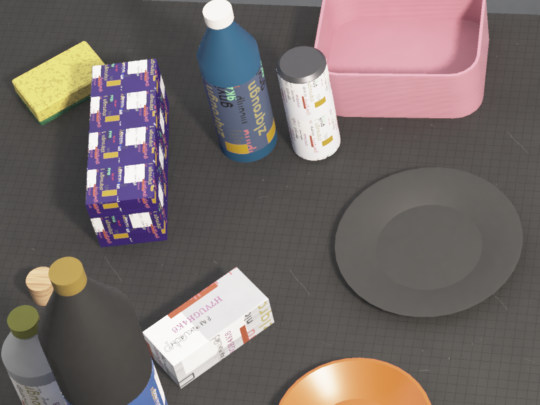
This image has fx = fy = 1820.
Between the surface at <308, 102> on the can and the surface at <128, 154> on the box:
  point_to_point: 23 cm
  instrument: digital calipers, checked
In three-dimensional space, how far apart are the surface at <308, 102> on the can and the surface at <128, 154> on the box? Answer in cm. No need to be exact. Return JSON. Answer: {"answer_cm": 23}
